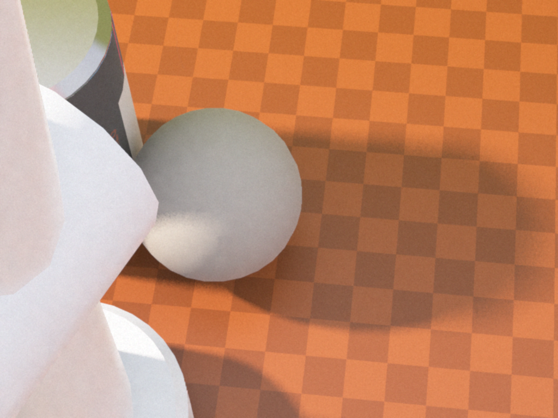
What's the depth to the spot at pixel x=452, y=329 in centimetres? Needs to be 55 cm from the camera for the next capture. 49.6
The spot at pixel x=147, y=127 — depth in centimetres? 54.7
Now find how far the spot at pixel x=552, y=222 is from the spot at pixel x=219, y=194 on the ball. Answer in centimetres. 14.5
